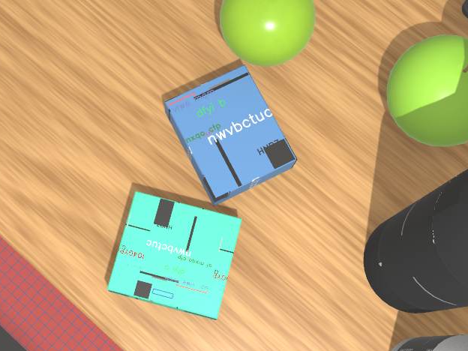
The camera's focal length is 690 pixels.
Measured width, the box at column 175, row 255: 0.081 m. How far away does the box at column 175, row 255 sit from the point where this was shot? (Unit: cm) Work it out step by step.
Physical size = 8.1 cm, as given
Endpoints: (121, 241), (229, 269)
Apparent size = √((229 - 121)² + (269 - 241)²) = 112 px
Distance = focal length · physical size / apparent size = 690 · 8.1 / 112 = 49.9 cm
